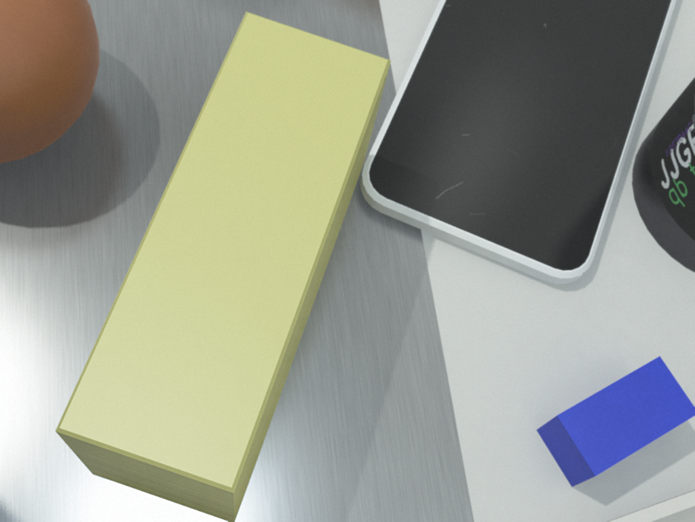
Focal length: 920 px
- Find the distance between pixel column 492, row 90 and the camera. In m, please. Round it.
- 0.31 m
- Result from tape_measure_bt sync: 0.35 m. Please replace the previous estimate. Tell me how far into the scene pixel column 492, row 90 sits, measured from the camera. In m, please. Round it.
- 0.35 m
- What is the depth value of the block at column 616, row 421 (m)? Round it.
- 0.29 m
